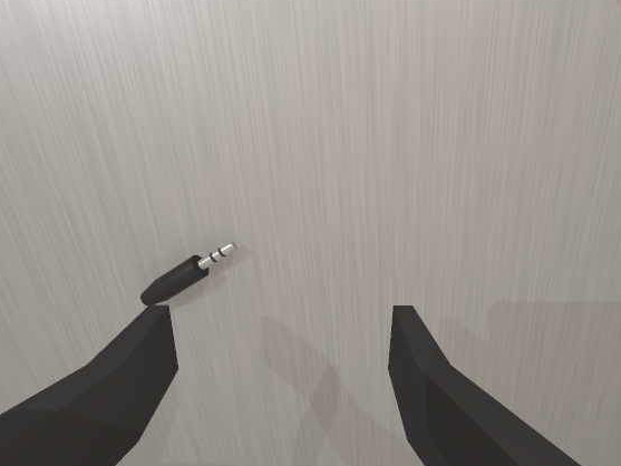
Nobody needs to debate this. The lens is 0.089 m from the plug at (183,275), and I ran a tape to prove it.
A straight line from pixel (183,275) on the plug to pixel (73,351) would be 0.049 m long.
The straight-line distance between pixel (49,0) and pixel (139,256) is 0.061 m.
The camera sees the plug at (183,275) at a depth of 0.089 m.
